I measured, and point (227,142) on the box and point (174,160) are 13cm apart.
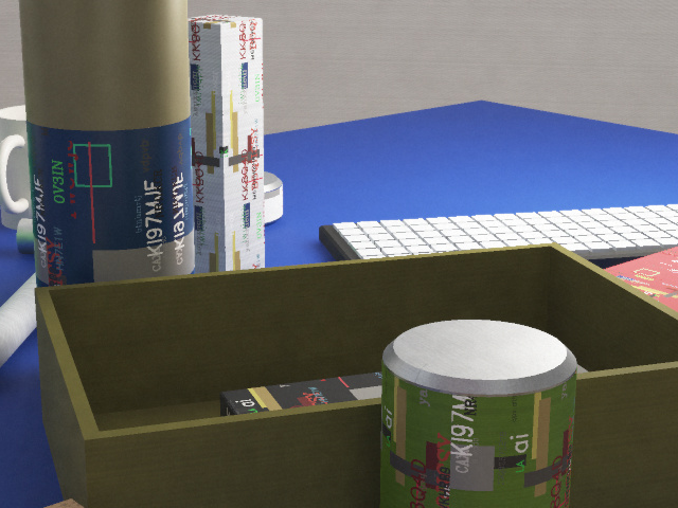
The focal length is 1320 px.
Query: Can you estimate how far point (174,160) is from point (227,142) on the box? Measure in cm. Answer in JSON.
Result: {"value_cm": 13}
